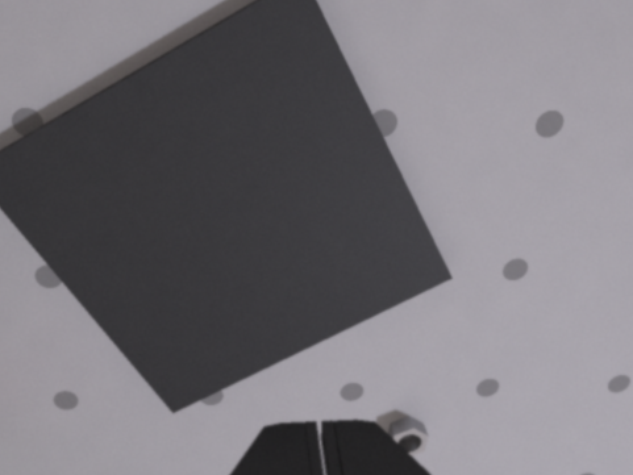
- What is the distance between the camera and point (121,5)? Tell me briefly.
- Point (121,5) sits about 177 millimeters away.
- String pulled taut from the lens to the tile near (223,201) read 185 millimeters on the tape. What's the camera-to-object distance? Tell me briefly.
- No need to estimate: it's 185 millimeters.
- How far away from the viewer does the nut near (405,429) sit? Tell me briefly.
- 232 millimeters from the camera.
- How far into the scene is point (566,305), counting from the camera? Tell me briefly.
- 223 millimeters from the camera.
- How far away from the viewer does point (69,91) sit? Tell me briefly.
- Depth: 169 millimeters.
